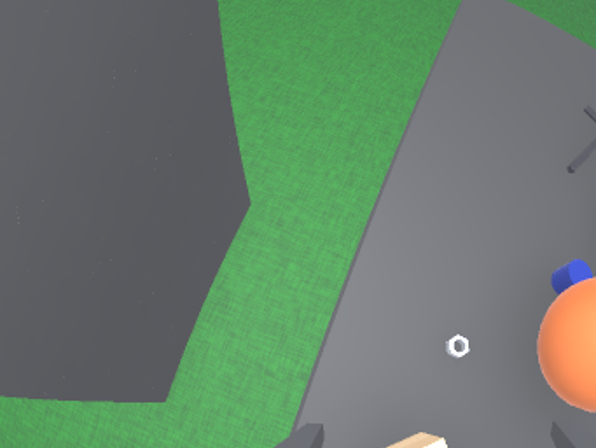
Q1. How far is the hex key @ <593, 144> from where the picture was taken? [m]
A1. ~0.222 m

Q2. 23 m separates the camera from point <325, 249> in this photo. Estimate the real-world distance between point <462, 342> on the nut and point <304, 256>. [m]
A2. ~0.8 m

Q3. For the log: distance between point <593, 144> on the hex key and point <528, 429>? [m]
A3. ~0.207 m

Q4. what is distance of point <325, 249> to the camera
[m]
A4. About 0.973 m, going by the photo. Is 23 m a typo?

